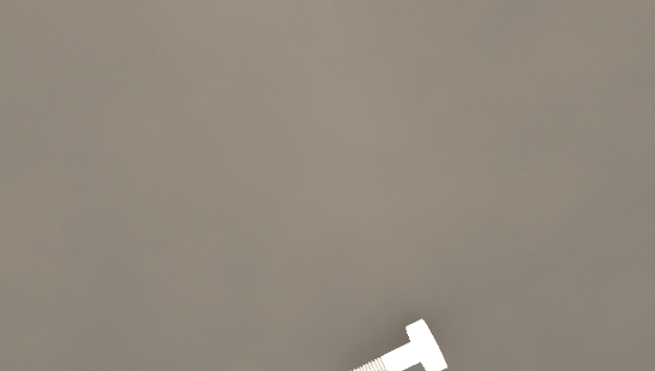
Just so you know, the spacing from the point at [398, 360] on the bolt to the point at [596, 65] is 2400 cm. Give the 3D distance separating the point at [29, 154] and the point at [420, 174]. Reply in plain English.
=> I'd say 9.9 cm.
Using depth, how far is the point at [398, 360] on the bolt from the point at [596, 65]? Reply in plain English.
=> 2400 cm can't be right. It looks like about 9 cm.
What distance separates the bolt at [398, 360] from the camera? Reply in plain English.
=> It's roughly 14.4 cm from the lens.
